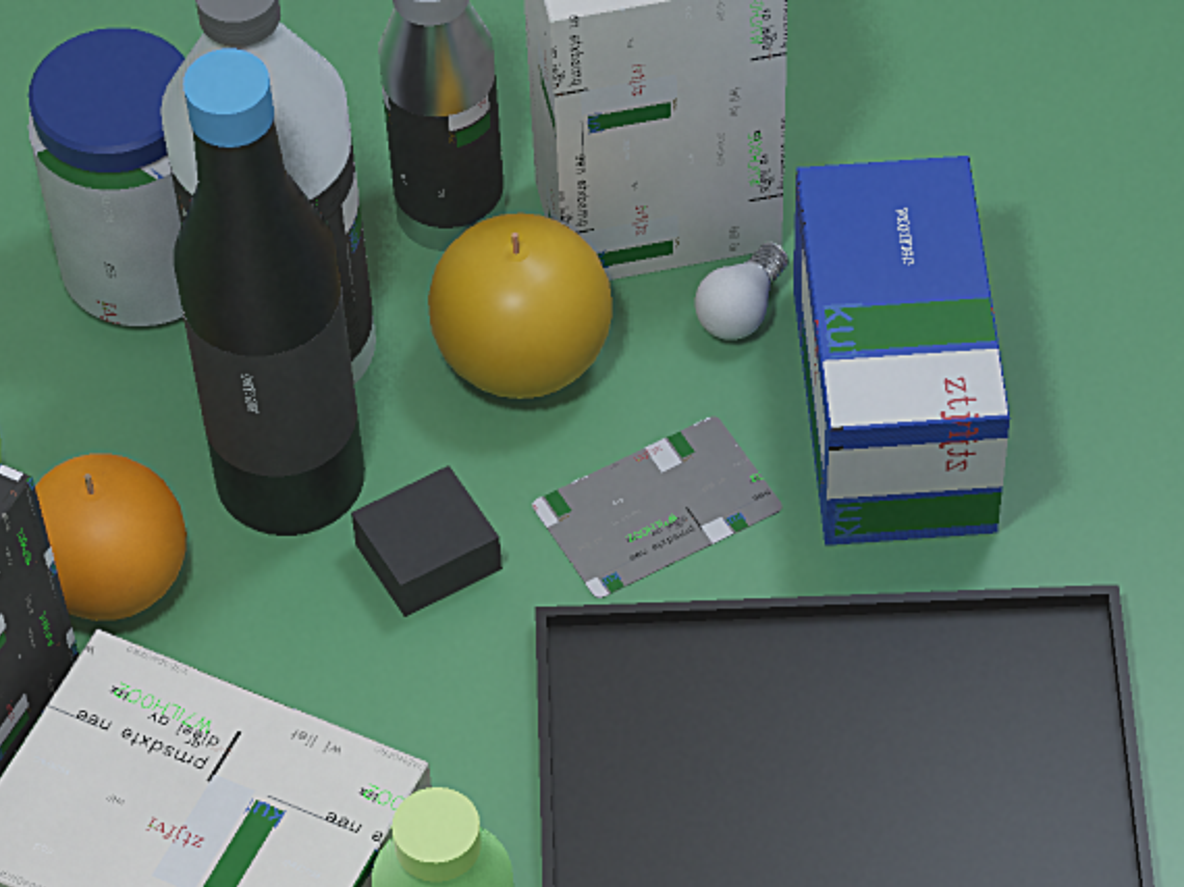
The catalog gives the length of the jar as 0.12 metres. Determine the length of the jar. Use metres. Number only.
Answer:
0.12
